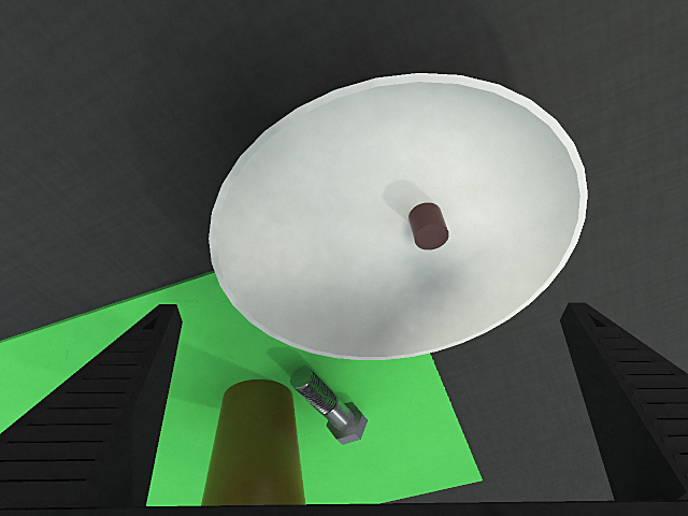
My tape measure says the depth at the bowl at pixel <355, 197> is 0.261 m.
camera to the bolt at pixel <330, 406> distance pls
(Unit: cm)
37.5
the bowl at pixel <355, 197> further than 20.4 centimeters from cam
yes
